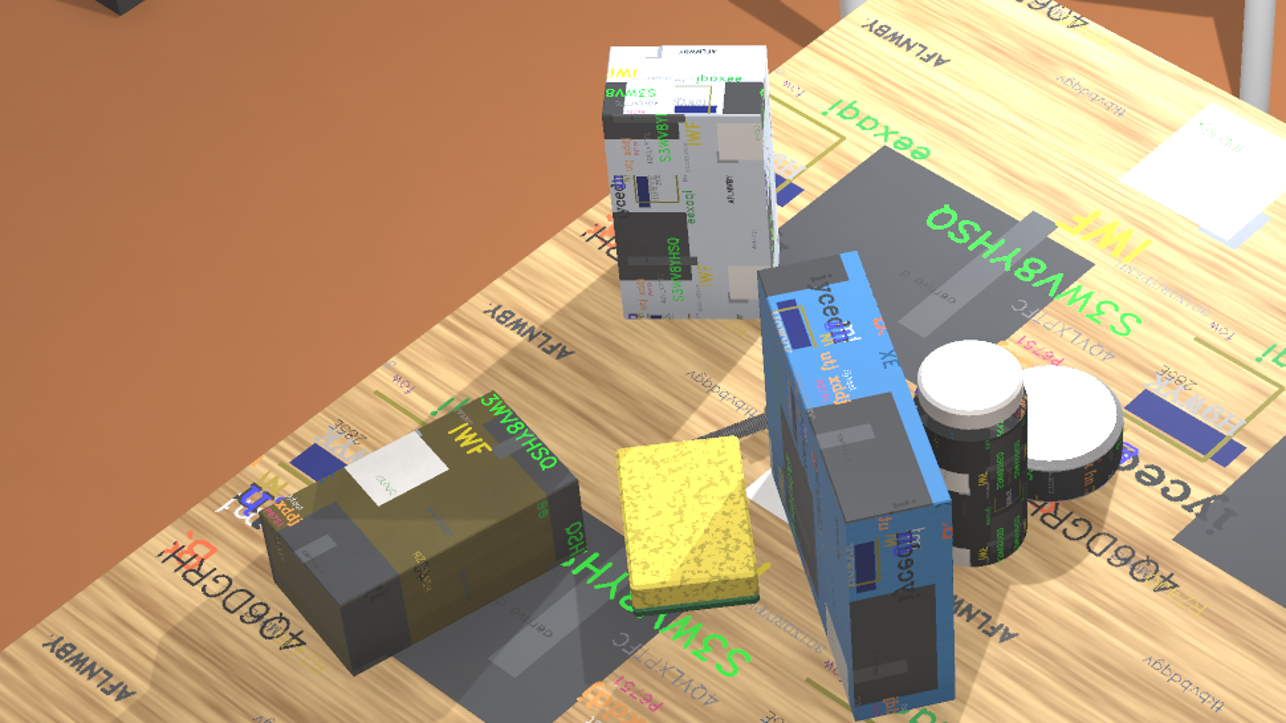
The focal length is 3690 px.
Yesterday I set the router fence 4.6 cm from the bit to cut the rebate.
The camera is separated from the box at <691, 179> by 217 cm.
